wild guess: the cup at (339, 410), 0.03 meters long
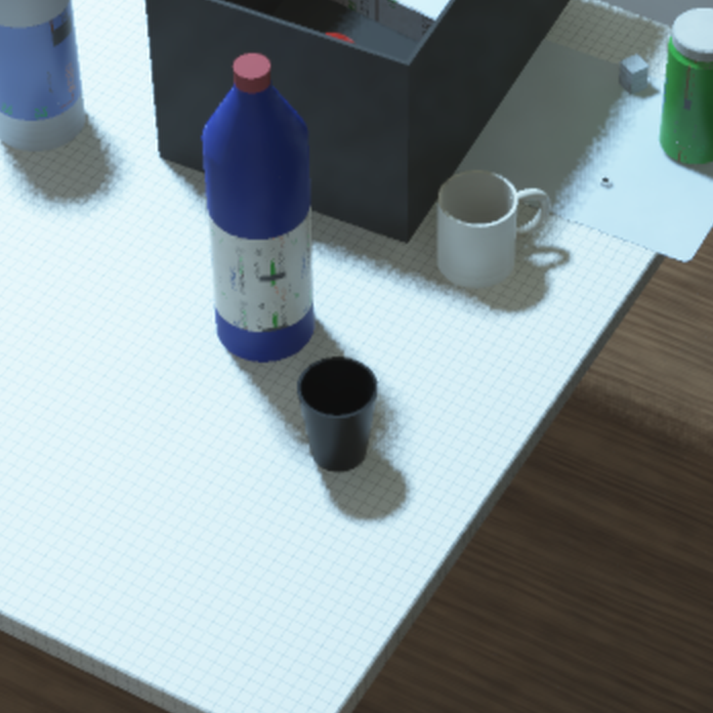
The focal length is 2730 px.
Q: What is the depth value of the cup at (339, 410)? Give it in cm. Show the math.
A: Physical span: about 9.7 cm
Edges: (338, 357), (338, 472)
Span in pixels = 472 - 357 = 115 px
Depth = focal length * physical span / span in pixels = 2730 * 9.7 / 115 = 230.3 cm
